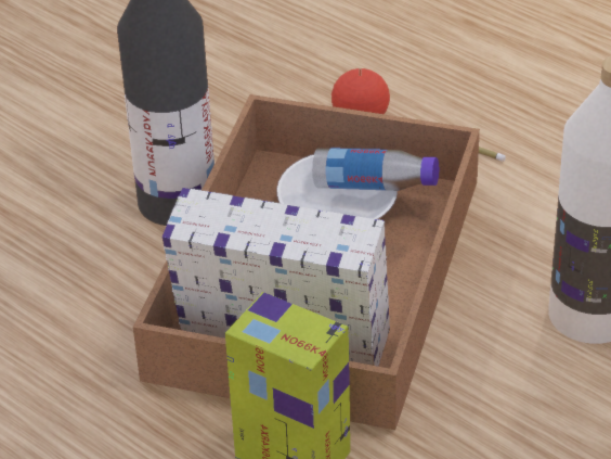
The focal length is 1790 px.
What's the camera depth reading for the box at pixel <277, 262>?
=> Approximately 5.4 feet.
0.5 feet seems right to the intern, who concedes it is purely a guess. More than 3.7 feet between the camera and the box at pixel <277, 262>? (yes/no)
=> Yes.
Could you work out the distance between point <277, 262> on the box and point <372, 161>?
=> Just about 0.9 feet.
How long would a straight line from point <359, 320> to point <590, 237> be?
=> About 0.8 feet.
